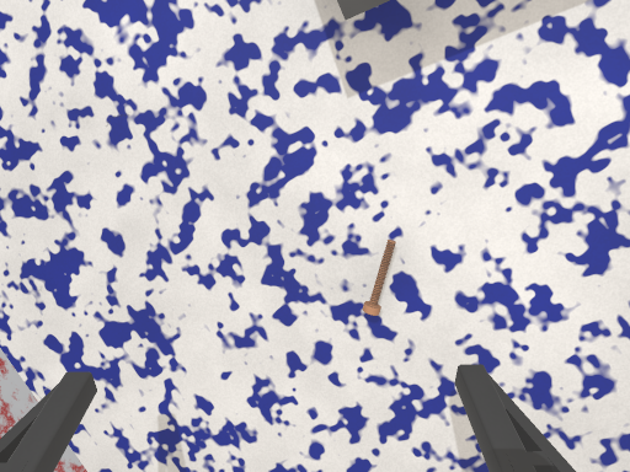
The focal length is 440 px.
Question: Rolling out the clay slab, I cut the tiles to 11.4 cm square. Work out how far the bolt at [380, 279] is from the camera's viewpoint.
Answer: I'd estimate 14.1 cm.

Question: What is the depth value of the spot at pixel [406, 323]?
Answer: The camera is 14.6 cm from the spot at pixel [406, 323].

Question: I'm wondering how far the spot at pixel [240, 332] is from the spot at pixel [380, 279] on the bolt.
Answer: About 5.5 cm.

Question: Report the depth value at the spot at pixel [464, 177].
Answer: Somewhere near 13.4 cm.

